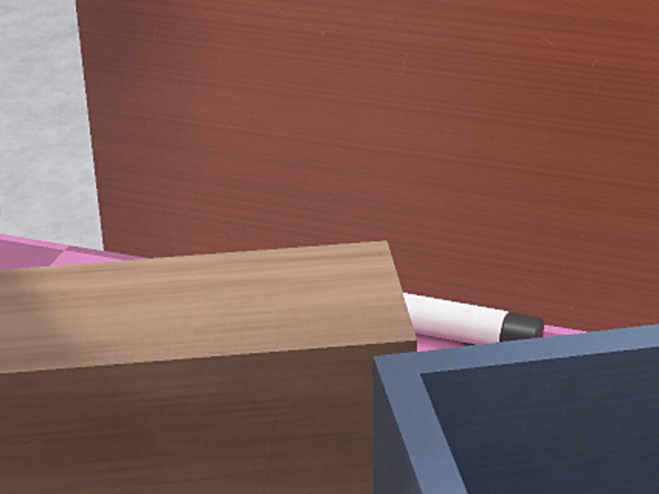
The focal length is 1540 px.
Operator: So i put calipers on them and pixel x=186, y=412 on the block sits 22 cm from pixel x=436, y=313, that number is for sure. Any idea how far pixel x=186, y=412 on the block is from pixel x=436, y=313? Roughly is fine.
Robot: 22 cm
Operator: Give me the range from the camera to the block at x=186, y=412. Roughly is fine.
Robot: 59 cm
